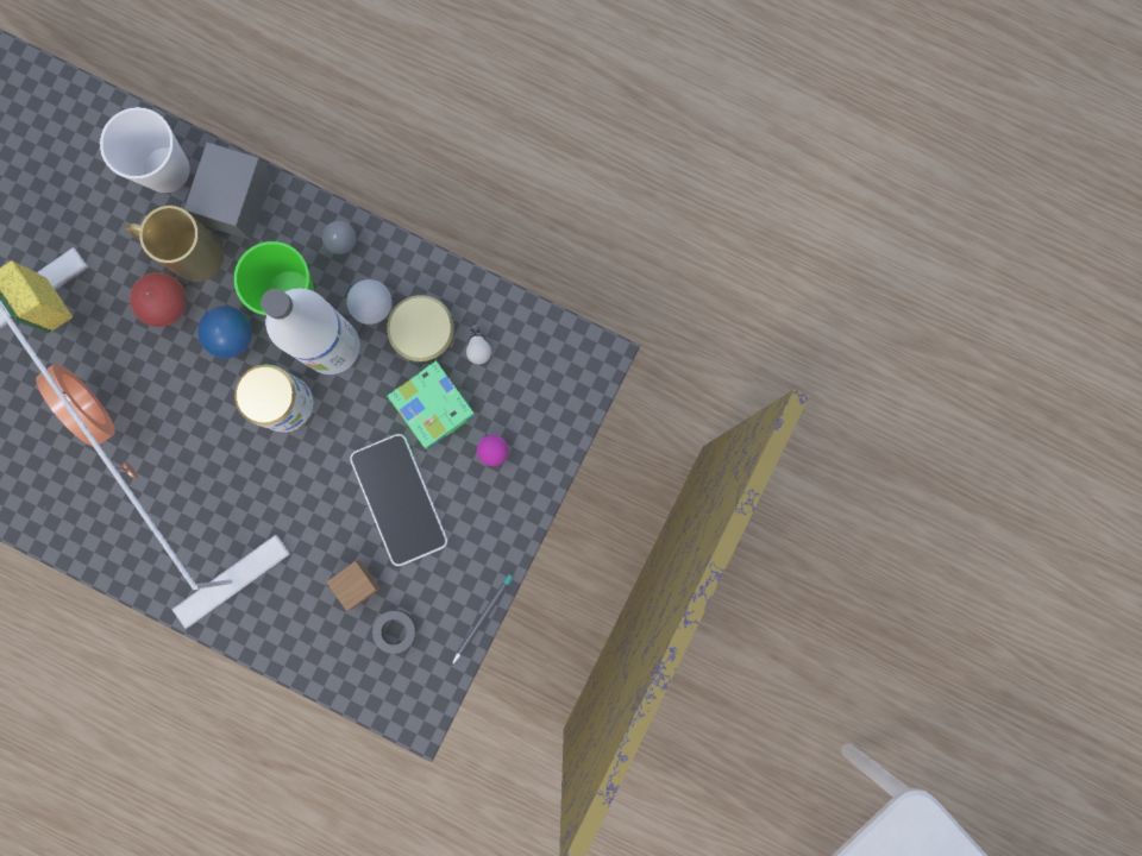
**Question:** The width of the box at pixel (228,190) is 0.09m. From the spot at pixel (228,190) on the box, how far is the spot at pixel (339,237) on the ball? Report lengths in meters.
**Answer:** It comes to 0.14m.

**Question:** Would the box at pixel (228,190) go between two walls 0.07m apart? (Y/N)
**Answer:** N

